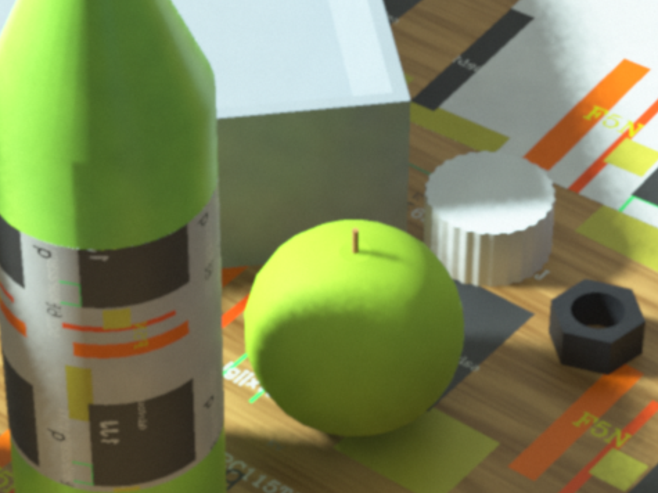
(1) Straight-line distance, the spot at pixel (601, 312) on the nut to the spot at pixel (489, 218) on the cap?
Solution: 5.7cm
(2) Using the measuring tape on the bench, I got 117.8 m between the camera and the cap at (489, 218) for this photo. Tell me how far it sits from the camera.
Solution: About 117.8cm, going by the photo. Is 117.8 m a typo?
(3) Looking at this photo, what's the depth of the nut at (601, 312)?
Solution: 116.7cm
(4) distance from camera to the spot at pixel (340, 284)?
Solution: 108.1cm
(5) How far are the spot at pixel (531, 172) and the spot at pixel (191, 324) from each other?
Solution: 23cm
